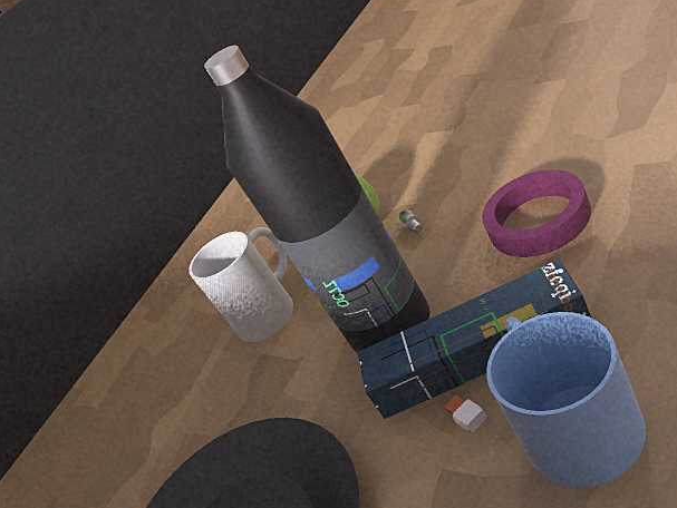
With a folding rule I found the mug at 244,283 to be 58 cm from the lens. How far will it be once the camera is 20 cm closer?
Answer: 38 cm.
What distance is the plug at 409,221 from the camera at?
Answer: 62 cm.
